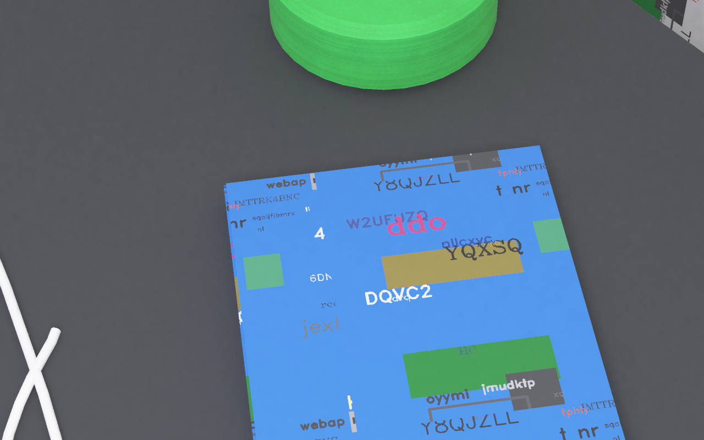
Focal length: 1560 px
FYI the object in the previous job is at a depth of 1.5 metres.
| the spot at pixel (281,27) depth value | 0.619 metres. |
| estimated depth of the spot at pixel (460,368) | 0.521 metres. |
